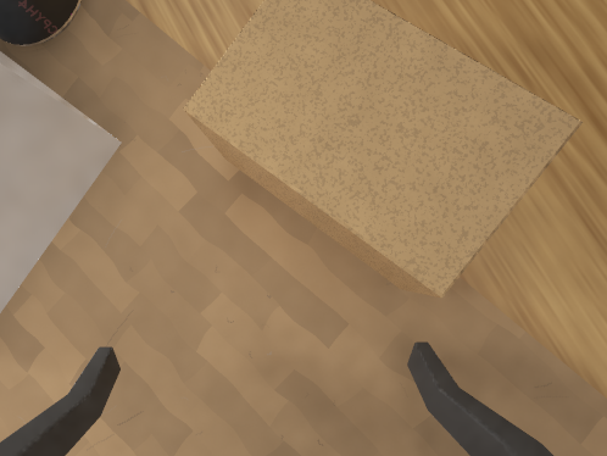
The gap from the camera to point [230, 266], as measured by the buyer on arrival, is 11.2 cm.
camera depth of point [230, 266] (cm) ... 11.2
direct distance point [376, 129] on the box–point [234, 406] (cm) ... 9.5
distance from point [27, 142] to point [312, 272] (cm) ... 9.4
